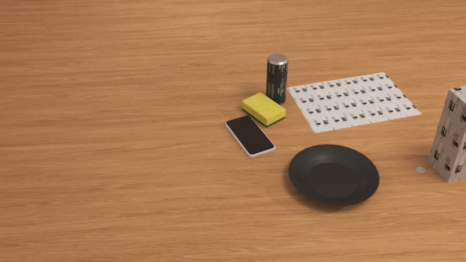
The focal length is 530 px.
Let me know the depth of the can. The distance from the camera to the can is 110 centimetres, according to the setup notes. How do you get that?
Distance from the camera ≈ 110.0 cm (your figure)
No estimate is needed, so the answer is 110.0 cm.
